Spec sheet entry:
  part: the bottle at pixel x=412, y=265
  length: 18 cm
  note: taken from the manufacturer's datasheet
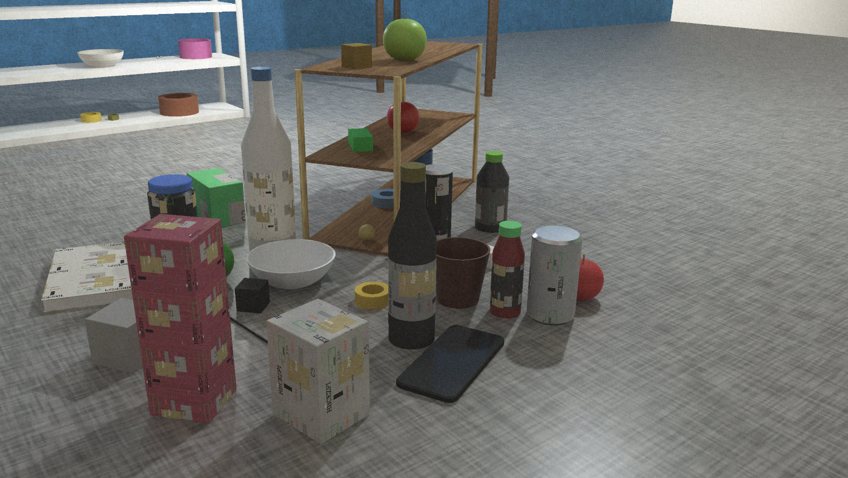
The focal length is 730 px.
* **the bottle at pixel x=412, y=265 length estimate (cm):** 18
